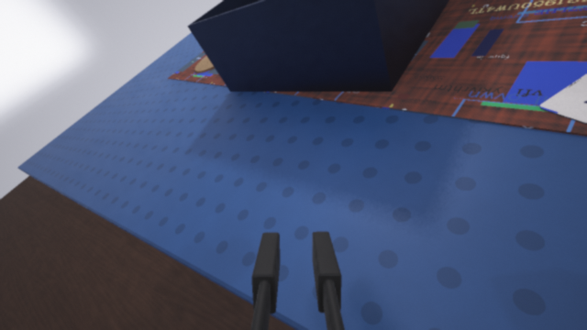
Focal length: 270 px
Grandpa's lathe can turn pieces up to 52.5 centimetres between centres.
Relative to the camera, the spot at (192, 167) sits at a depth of 26.6 centimetres.
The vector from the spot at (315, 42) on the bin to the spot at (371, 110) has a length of 7.4 centimetres.
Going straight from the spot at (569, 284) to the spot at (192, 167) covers 26.6 centimetres.
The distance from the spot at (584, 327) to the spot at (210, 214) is 19.9 centimetres.
